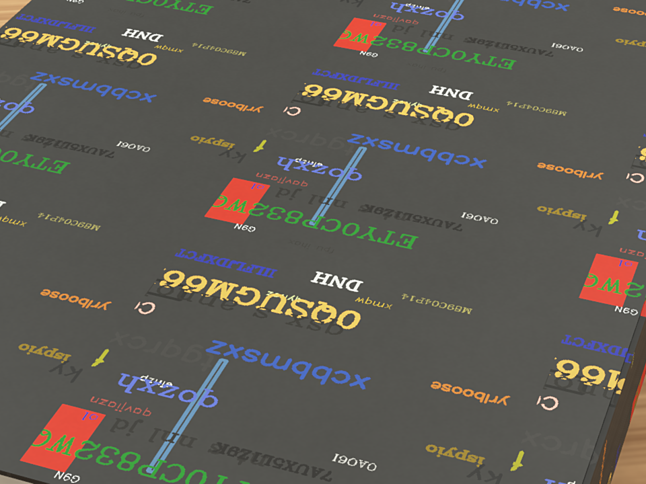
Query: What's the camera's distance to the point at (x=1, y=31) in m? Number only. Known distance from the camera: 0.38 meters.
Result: 0.38
